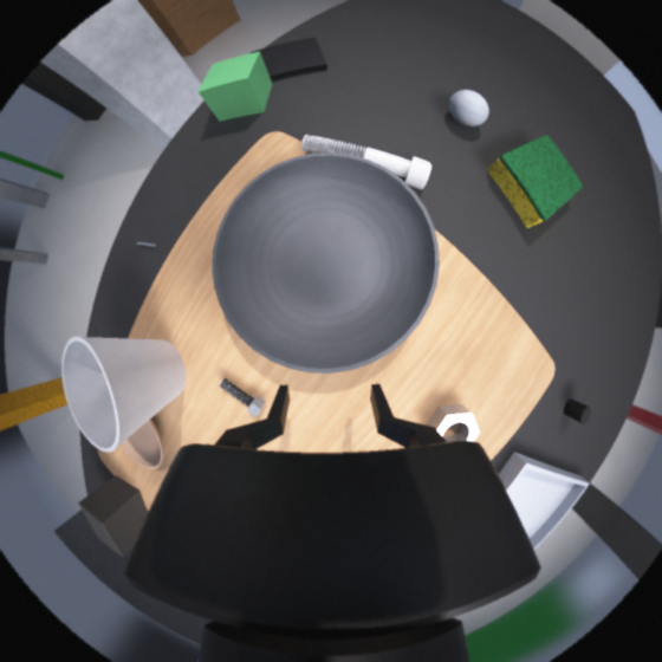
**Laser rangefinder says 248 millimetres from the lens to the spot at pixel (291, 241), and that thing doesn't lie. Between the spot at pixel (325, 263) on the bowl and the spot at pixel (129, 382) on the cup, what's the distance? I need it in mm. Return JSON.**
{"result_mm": 226}

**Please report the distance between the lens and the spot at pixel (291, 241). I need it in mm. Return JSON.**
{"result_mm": 248}

